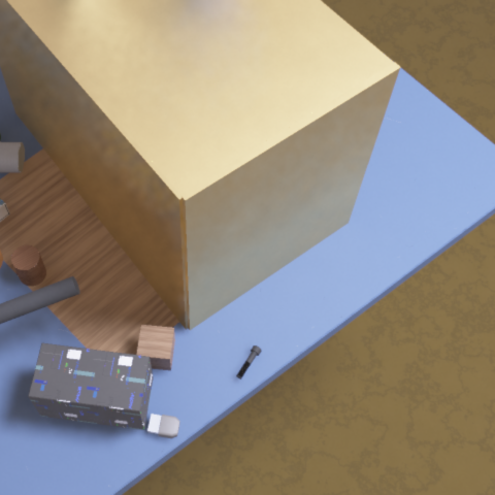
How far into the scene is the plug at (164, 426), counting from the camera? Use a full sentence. Along the camera's viewing axis, the plug at (164, 426) is 85.7 cm out.
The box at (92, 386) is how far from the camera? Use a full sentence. Along the camera's viewing axis, the box at (92, 386) is 81.9 cm out.
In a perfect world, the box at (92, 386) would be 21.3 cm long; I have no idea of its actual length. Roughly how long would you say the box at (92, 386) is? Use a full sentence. The true length of the box at (92, 386), not its pixel size, is 13.3 cm.
